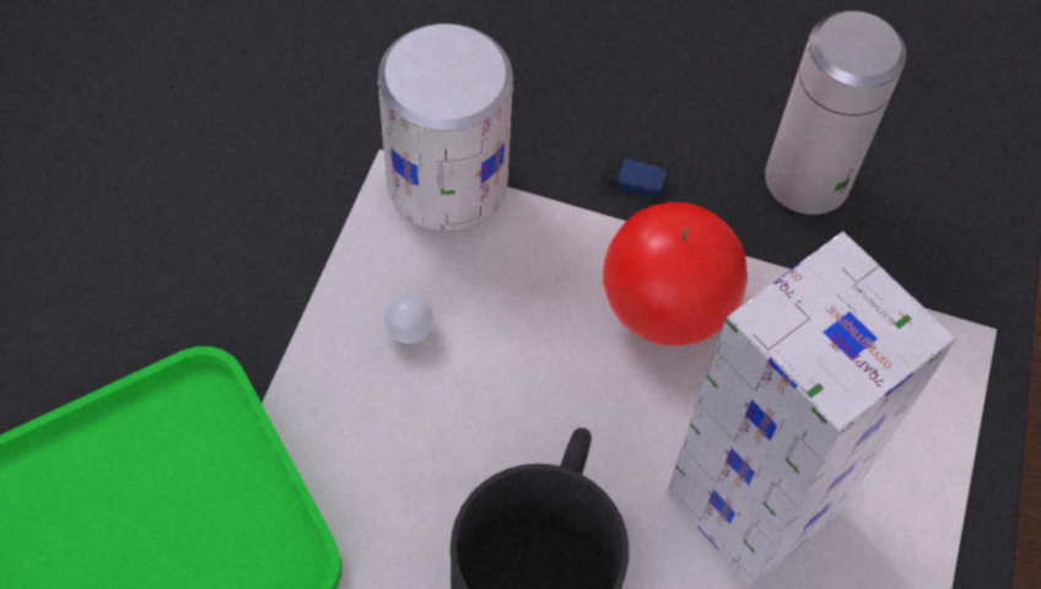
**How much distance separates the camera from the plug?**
roughly 854 mm

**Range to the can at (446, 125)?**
roughly 747 mm

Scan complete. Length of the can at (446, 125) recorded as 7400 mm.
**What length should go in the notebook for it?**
I think there's been a mix-up: it looks like 125 mm, not 7400 mm.

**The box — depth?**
roughly 577 mm

